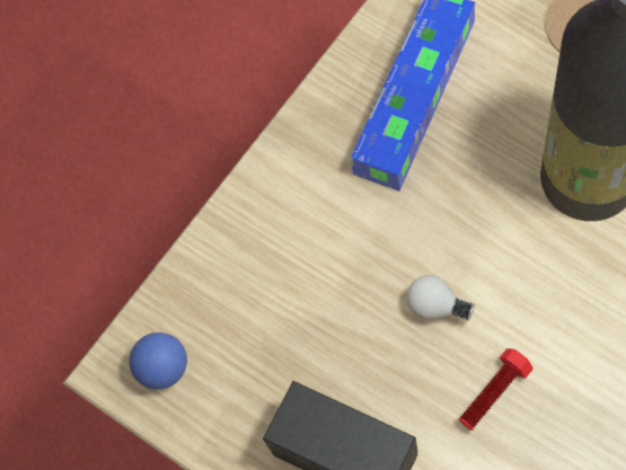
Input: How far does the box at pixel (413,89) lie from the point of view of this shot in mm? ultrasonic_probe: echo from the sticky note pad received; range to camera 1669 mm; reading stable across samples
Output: 1105 mm.
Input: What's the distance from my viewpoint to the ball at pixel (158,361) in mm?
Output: 1028 mm.
